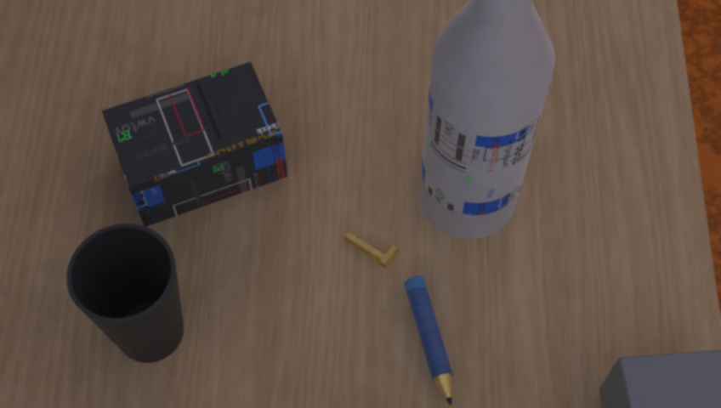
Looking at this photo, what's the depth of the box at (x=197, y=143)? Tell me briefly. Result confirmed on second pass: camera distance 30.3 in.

Along the camera's viewing axis, the box at (x=197, y=143) is 30.3 in out.

